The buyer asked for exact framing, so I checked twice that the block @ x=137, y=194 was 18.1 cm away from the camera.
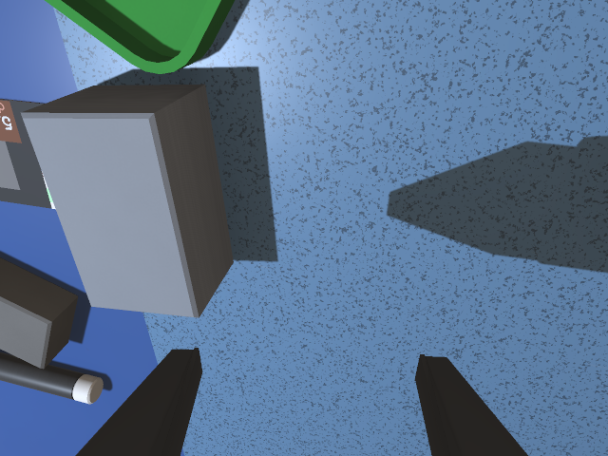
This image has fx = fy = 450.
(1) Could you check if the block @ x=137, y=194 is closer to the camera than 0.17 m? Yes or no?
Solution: no
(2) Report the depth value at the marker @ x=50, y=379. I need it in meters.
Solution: 0.322
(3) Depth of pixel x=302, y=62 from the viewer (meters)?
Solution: 0.191
